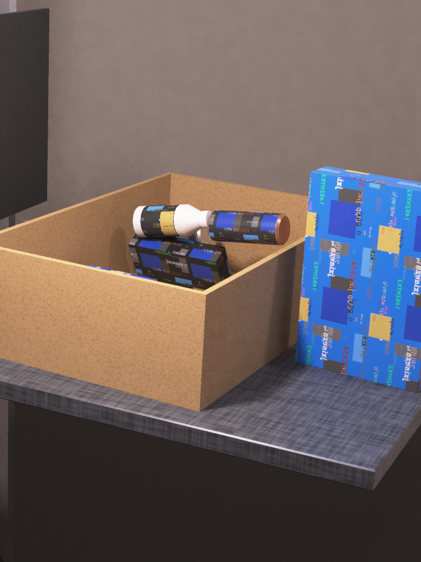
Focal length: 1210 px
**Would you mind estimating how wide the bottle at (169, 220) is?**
0.05 m.

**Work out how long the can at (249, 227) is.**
0.14 m.

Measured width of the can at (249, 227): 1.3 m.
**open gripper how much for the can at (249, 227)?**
It looks closer to 0.05 m, so I'd double-check that 1.3 m.

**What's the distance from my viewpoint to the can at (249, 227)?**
2 m.

